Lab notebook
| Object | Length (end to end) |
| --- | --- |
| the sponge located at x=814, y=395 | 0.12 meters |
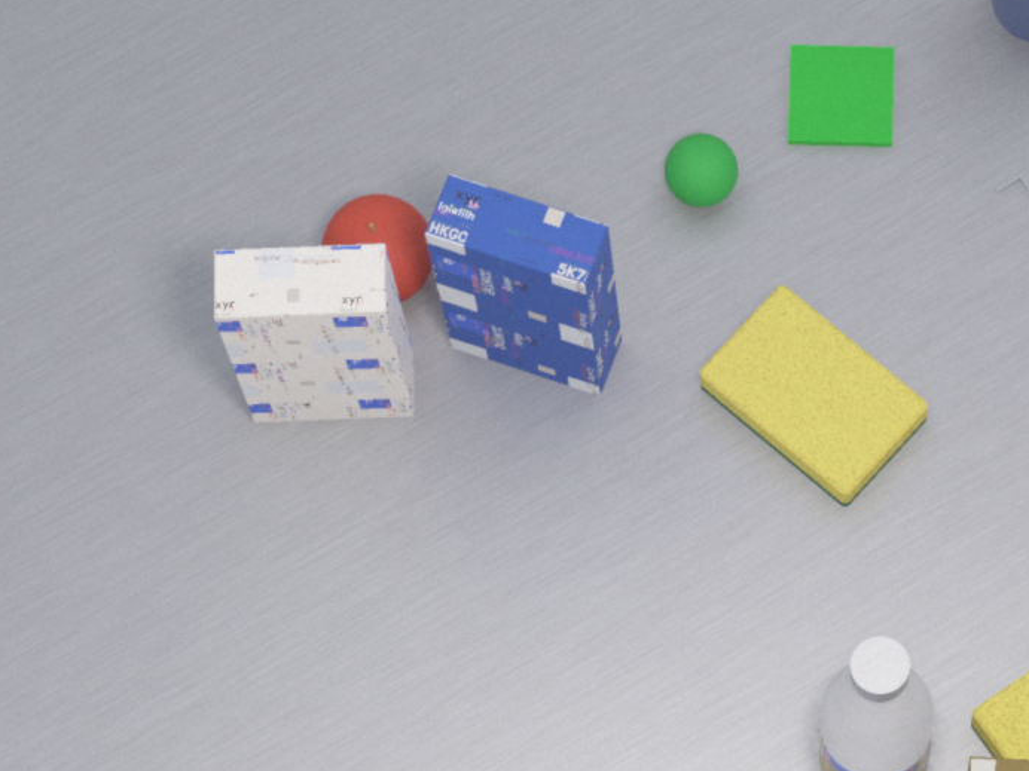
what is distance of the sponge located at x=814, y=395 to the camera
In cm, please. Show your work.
True size = 12.0 cm, as given
Edges: (736, 331), (889, 458)
Size in pixels = √((889 − 736)² + (458 − 331)²) = 199 px
Focal length ≈ 4210 px
Distance = focal length × true size / size in pixels = 4210 × 12.0 / 199 = 253.9 cm
